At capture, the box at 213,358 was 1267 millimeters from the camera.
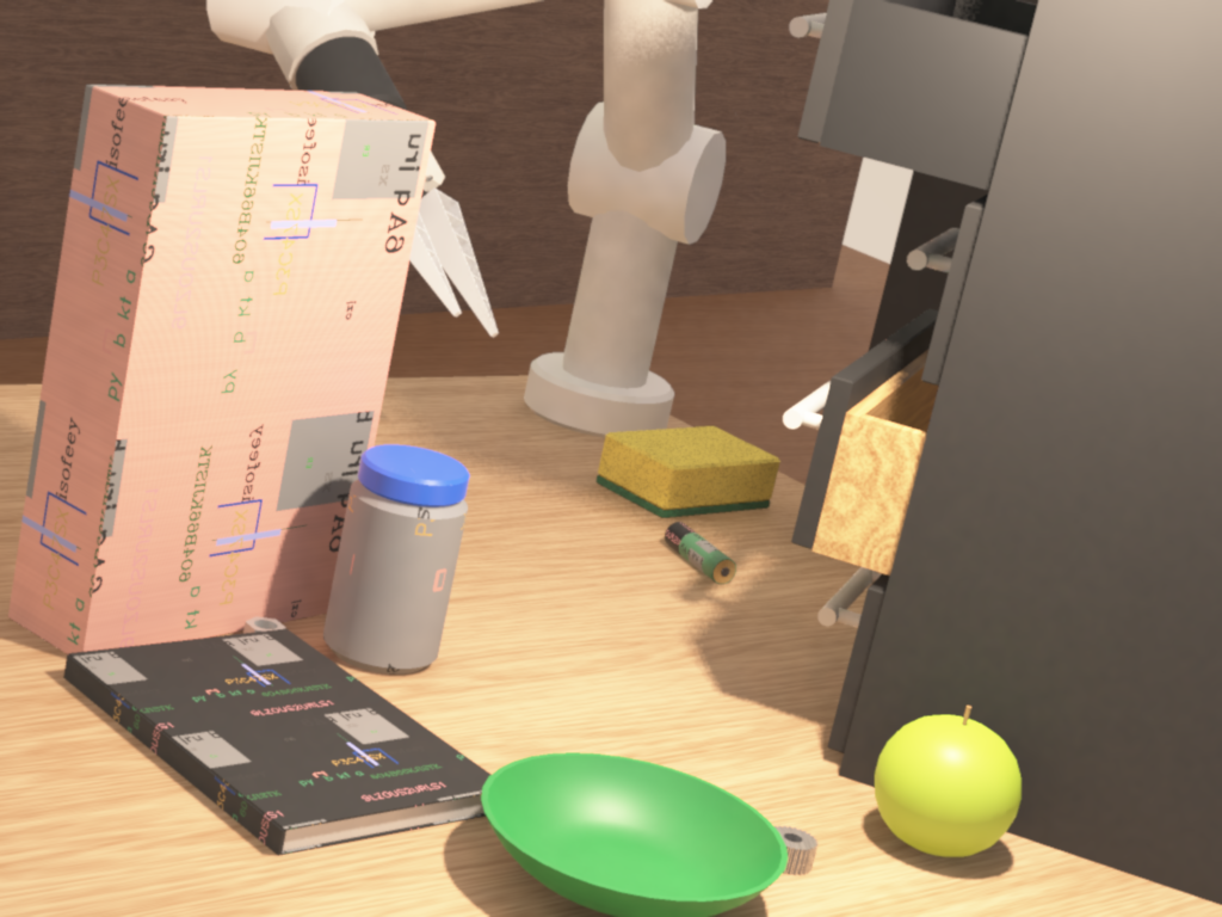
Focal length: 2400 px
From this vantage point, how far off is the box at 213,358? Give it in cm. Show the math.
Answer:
Depth ≈ 126.7 cm (from the question)
So the depth is 126.7 cm.
